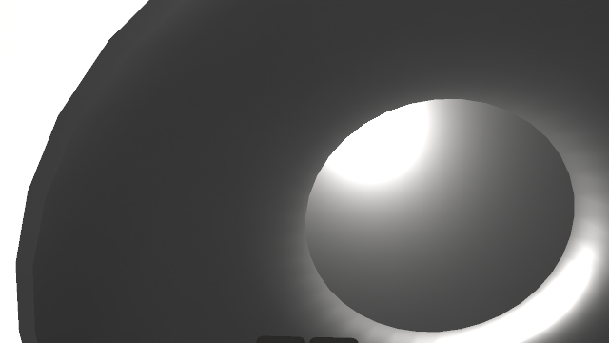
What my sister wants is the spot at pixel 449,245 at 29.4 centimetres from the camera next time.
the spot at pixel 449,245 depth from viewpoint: 16.3 centimetres.
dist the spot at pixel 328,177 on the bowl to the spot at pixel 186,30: 6.3 centimetres.
